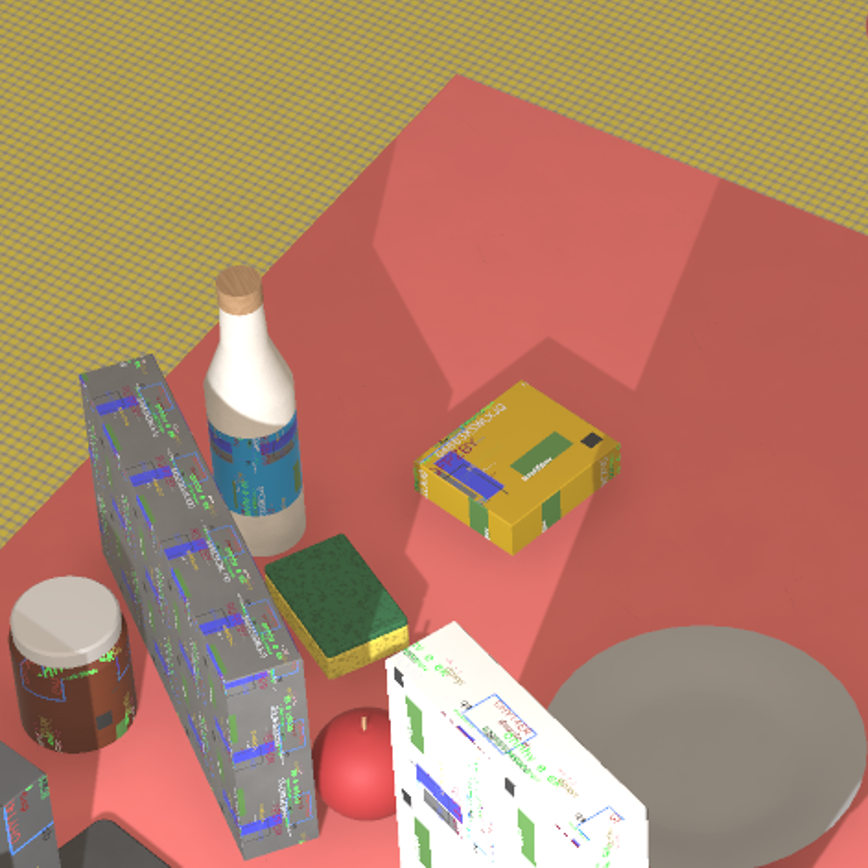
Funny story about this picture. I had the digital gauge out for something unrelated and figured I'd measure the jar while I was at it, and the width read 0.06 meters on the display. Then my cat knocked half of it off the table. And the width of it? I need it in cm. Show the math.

True span ≈ 6.0 cm, as given
No estimate is needed, so the answer is 6.0 cm.
